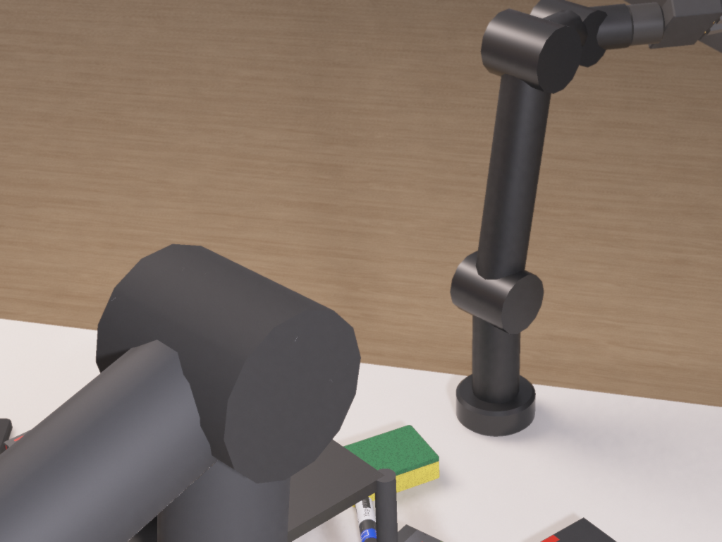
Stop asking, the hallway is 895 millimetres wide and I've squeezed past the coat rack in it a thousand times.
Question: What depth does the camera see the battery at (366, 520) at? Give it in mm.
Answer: 1433 millimetres.

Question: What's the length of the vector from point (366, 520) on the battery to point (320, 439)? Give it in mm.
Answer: It's about 701 millimetres.

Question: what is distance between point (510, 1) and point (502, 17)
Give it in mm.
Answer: Around 3888 millimetres, point to point.

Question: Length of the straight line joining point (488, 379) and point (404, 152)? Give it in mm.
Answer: Straight line: 2623 millimetres.

